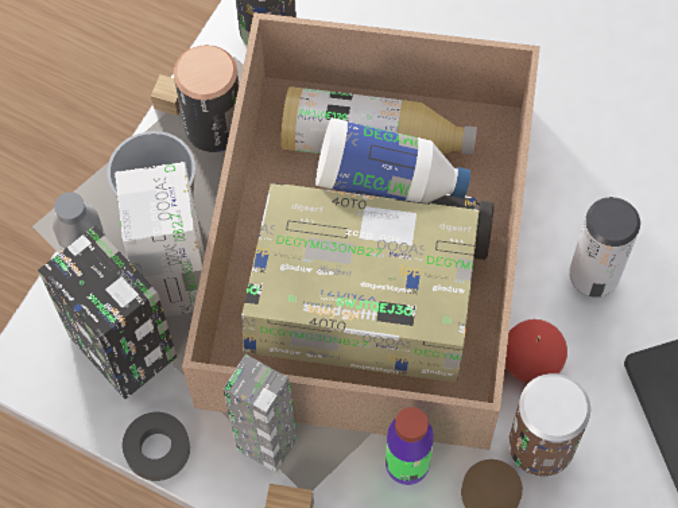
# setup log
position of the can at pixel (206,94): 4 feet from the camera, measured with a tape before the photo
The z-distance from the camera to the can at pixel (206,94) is 4 feet.
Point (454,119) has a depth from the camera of 4.3 feet.
